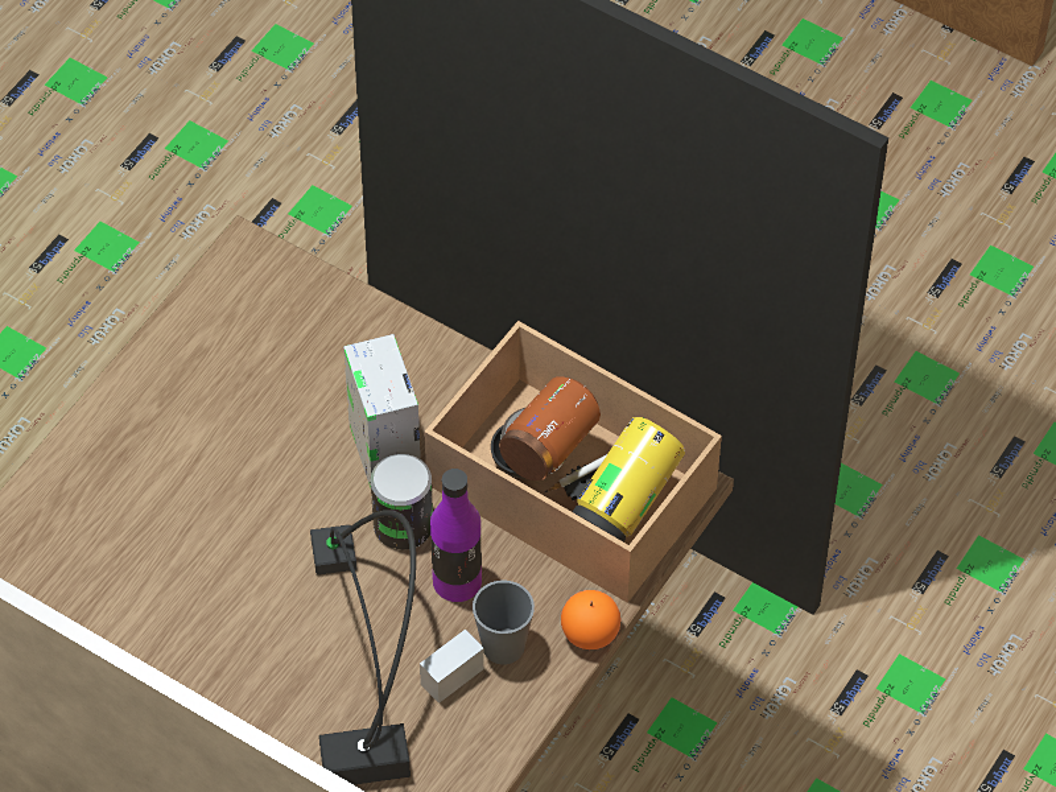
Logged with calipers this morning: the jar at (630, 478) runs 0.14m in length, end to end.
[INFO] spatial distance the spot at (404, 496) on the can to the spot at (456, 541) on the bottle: 0.11m
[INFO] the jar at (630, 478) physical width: 0.08m
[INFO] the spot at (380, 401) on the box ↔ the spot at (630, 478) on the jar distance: 0.31m
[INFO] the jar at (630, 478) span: 0.14m
